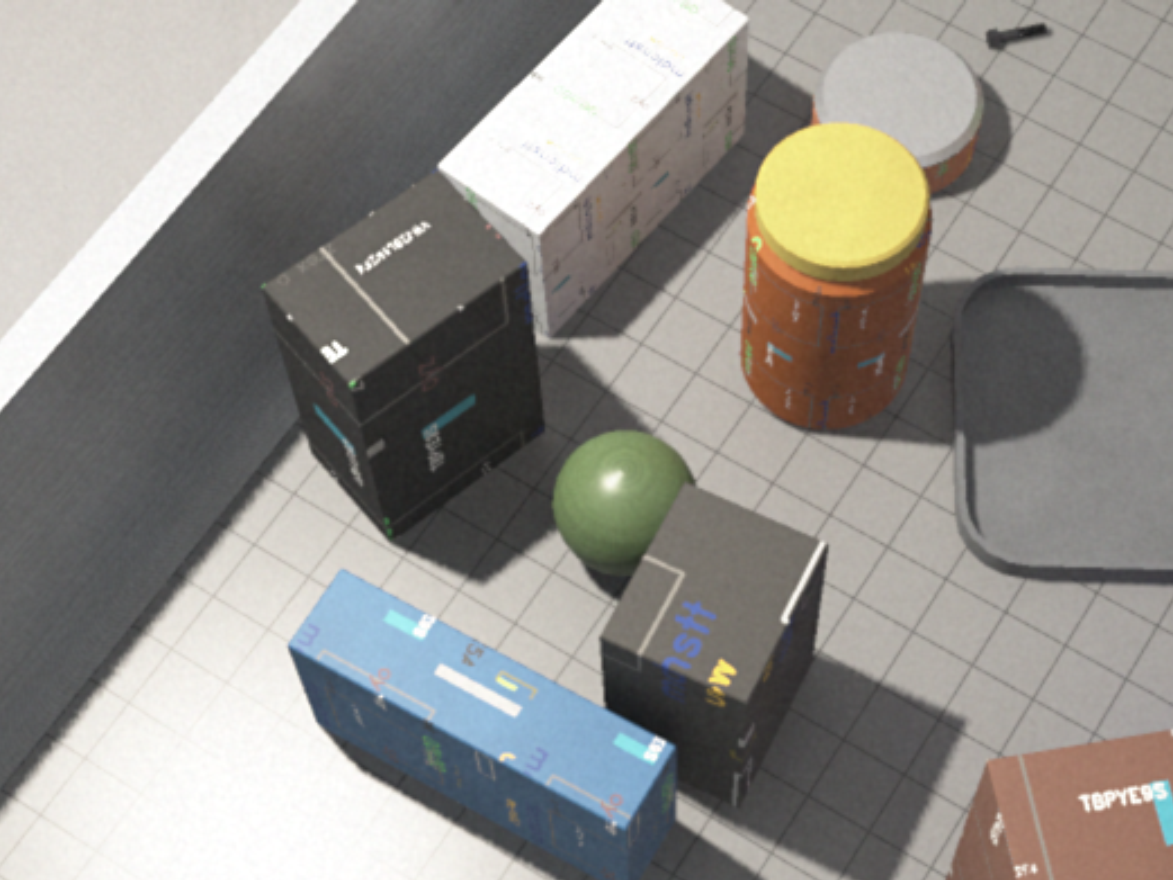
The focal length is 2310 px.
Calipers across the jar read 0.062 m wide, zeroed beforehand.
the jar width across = 0.062 m.
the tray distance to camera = 0.887 m.
